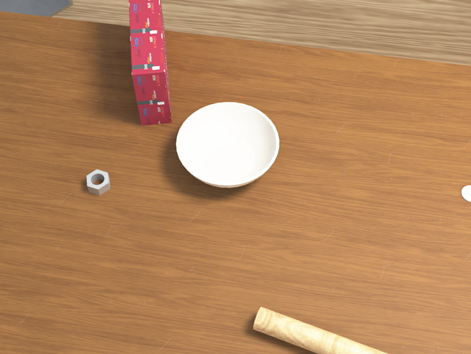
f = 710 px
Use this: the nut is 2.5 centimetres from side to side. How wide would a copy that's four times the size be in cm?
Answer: That comes to 10 centimetres.
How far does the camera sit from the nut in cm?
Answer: Depth: 80.9 centimetres.
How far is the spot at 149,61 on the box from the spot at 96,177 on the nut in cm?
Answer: 14.3 centimetres
